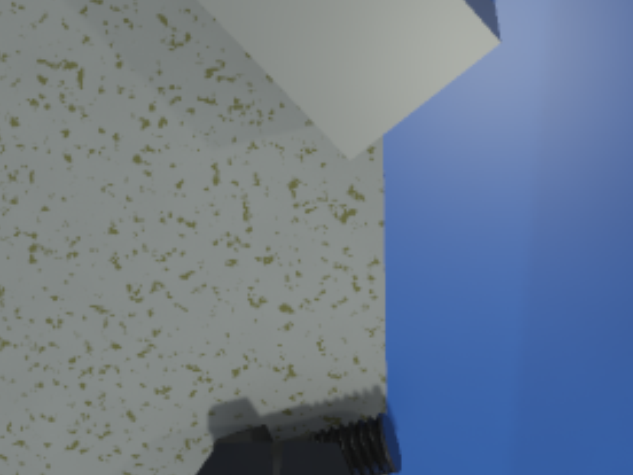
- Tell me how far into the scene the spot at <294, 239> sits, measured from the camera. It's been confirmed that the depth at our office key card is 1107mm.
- approx. 448mm
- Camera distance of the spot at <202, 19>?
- approx. 417mm
